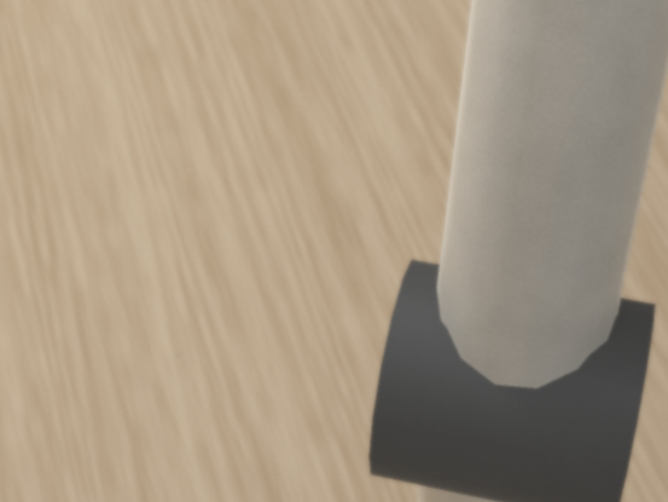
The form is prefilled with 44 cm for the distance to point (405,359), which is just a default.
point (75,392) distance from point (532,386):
28 cm
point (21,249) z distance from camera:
66 cm
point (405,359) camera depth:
38 cm
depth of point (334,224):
67 cm
